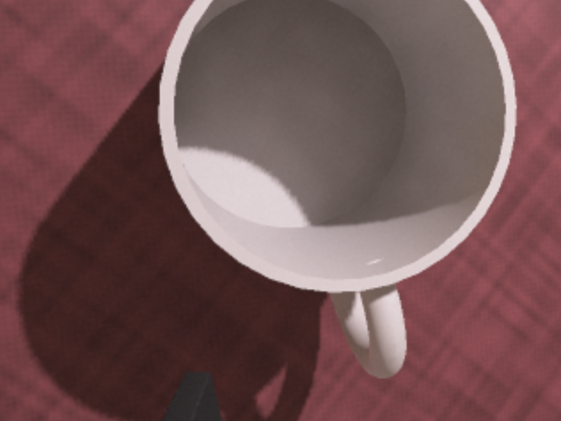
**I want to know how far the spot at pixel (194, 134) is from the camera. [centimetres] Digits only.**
25.2

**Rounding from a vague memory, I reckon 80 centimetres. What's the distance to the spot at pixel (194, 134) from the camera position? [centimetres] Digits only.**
25.2

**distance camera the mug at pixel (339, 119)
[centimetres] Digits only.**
25.8

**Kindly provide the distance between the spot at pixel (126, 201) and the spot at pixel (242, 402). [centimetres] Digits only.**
8

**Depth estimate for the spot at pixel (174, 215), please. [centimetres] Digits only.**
25.9

